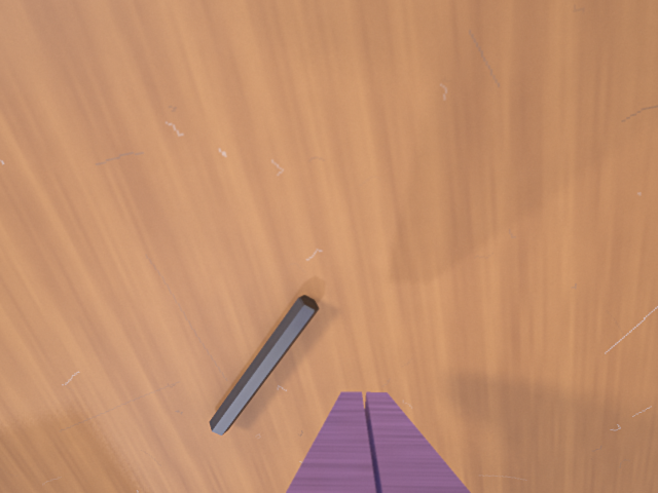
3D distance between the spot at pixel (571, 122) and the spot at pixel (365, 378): 3.3 in
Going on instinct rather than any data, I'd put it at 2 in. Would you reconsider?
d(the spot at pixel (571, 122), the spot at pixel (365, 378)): 3.3 in
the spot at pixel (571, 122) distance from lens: 4 in
